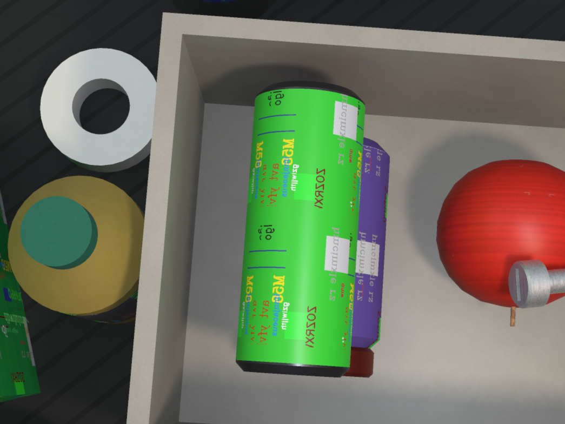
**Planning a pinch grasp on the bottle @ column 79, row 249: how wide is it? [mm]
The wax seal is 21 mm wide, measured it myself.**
61 mm

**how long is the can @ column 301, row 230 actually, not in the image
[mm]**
133 mm

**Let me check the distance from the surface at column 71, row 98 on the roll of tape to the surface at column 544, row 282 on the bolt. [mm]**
277 mm

